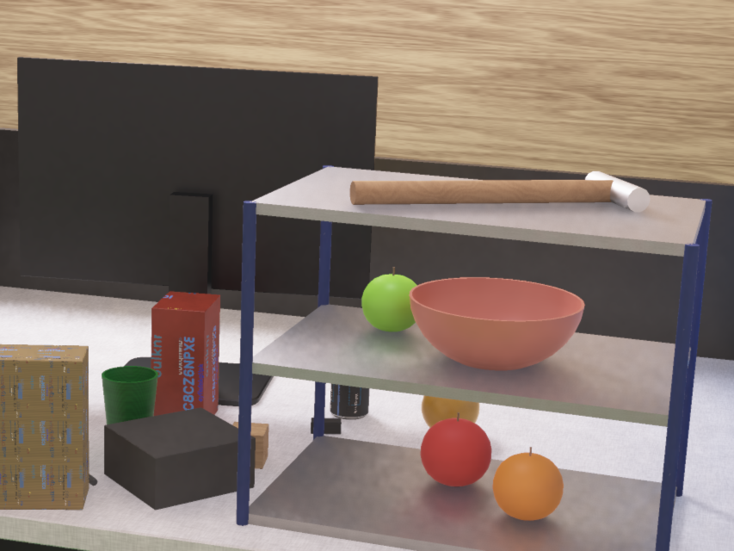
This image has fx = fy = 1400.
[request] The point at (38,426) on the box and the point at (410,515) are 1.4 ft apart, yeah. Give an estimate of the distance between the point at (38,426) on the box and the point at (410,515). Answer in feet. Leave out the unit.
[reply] 1.4
